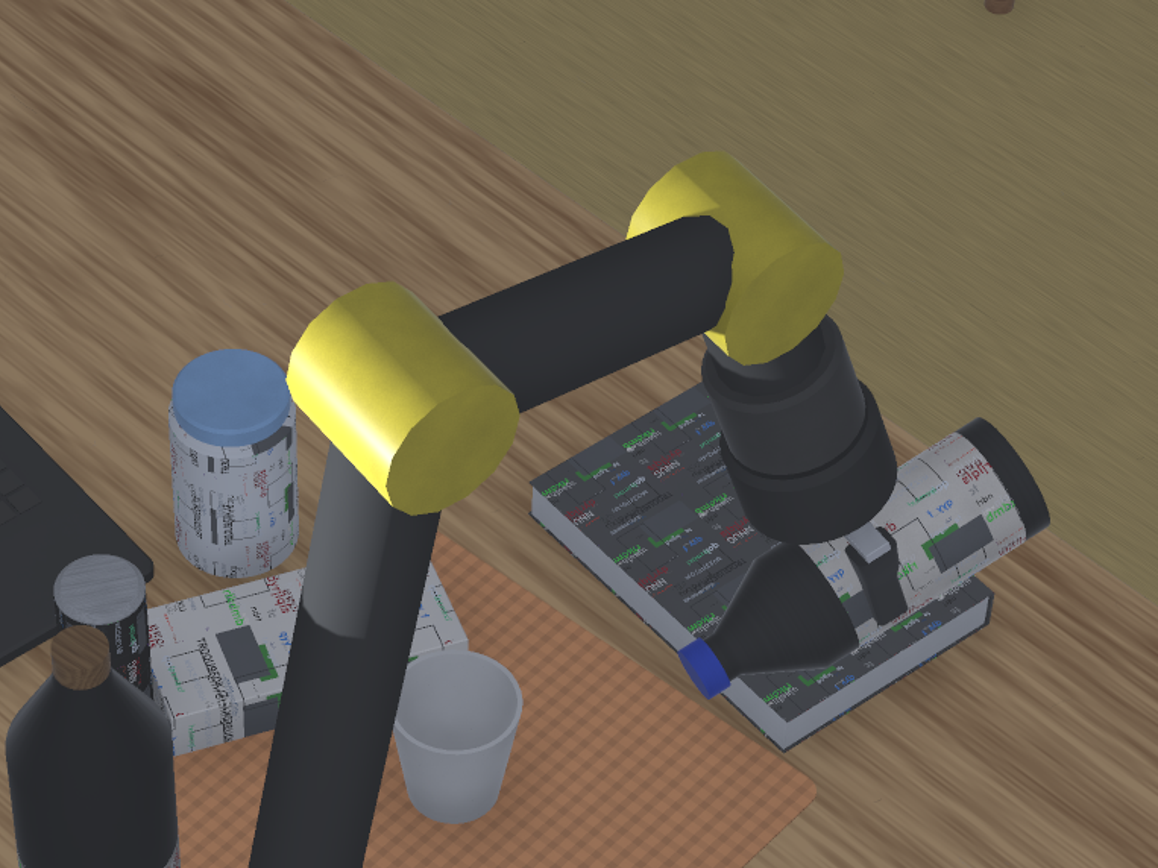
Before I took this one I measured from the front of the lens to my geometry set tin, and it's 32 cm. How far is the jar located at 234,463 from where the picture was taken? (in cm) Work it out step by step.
Physical size ≈ 14.6 cm
Endpoints: (229, 349), (238, 576)
Size in the image = √((238 - 229)² + (576 - 349)²) = 227 px
Focal length ≈ 4010 px
Distance = focal length · physical size / size in the image = 4010 · 14.6 / 227 = 257.9 cm
